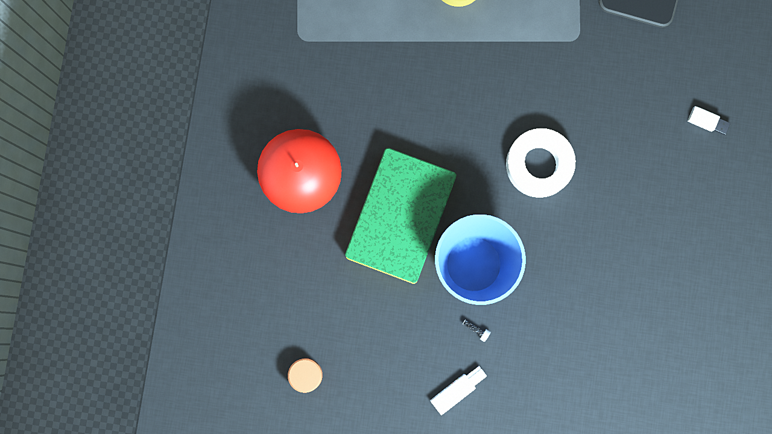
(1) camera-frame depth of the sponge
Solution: 113.3 cm
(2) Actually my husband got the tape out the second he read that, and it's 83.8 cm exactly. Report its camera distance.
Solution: 83.8 cm
